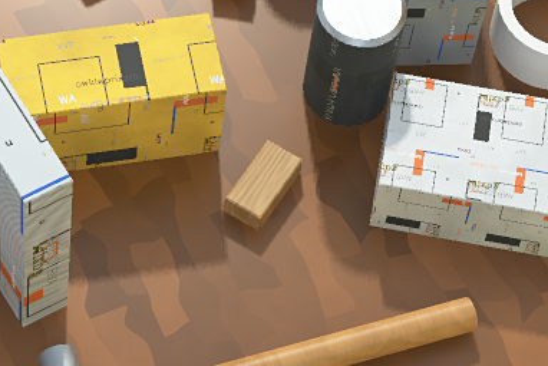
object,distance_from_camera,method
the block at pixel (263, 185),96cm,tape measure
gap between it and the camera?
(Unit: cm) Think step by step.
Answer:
Depth = 96.0 cm (given)
There's nothing to calculate: the depth is 96.0 cm.
